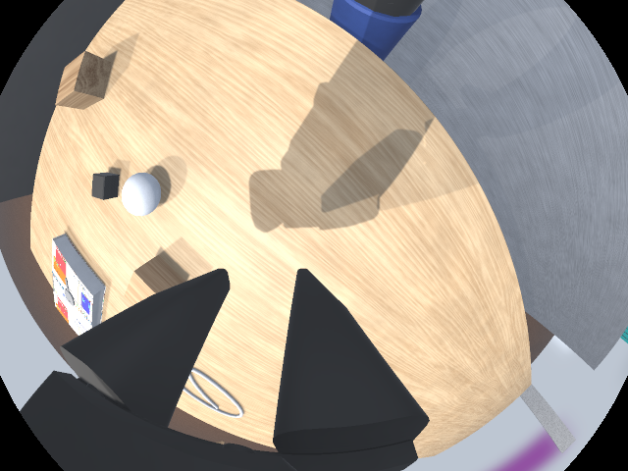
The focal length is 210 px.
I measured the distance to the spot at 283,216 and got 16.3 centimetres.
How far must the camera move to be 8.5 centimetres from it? 7.8 centimetres
